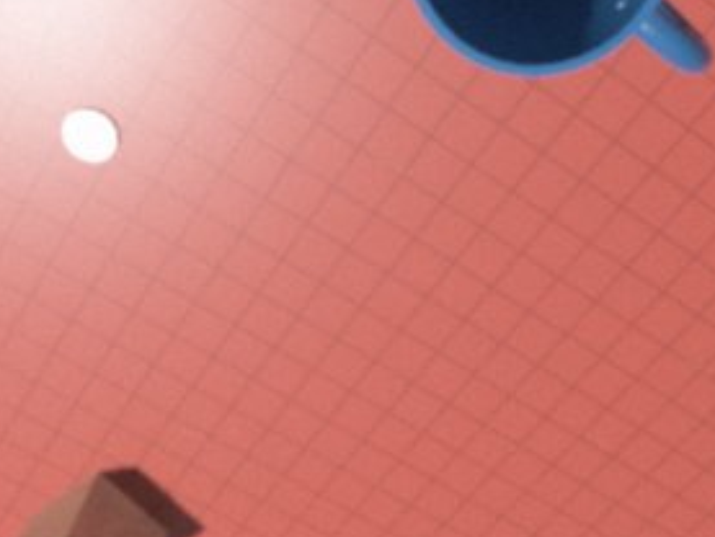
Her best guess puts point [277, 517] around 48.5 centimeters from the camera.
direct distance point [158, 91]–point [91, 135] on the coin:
3.3 centimeters
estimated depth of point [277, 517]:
48.1 centimeters
